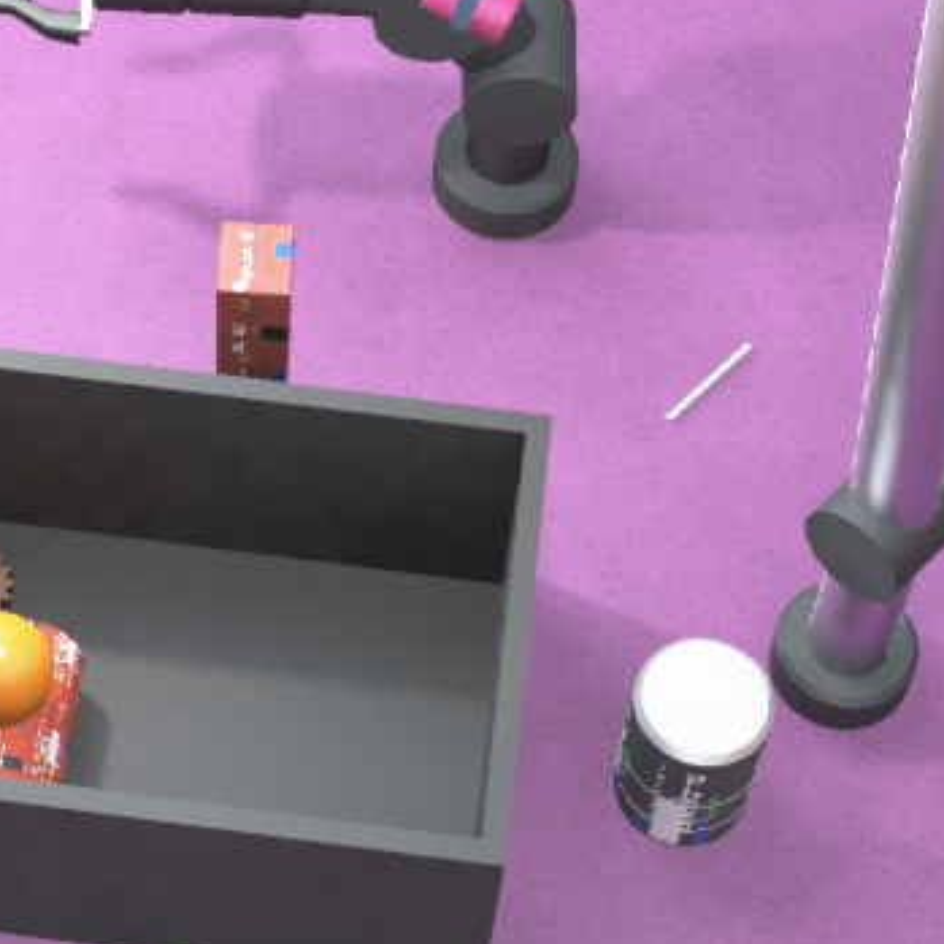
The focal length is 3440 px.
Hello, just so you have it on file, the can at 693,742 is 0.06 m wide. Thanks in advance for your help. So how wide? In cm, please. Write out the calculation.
Actual size = 6.0 cm (your figure)
So the width is 6.0 cm.
